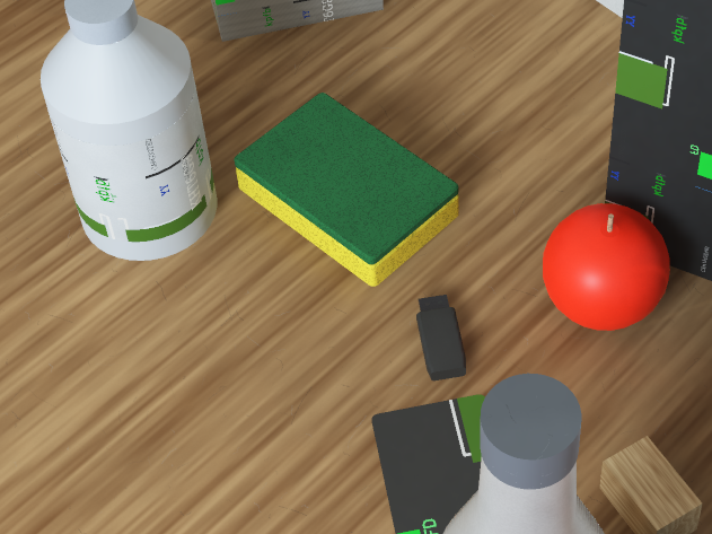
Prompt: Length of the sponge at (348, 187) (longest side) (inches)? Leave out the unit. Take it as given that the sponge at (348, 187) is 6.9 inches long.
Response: 6.9

